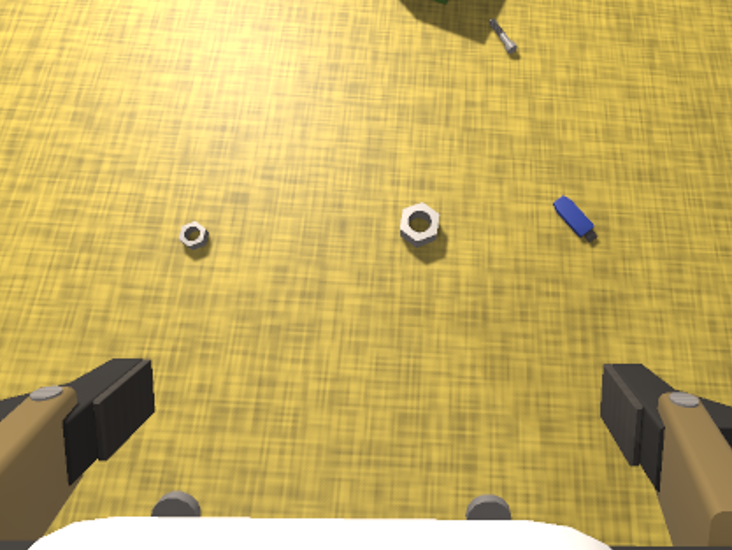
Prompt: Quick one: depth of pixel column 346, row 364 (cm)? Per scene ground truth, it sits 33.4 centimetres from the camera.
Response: 33.4 centimetres

